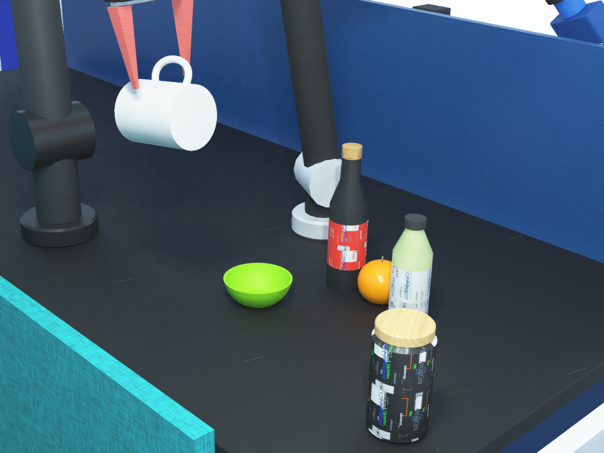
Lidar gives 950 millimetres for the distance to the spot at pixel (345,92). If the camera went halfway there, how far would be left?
475 millimetres
